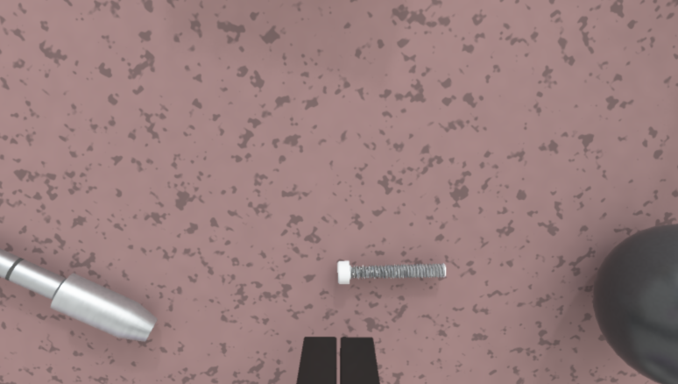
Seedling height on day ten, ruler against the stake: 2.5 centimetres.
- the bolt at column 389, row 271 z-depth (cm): 13.2
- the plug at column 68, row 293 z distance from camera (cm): 12.8
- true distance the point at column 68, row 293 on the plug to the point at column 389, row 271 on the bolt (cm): 8.5
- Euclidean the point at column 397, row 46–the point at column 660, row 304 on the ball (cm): 8.2
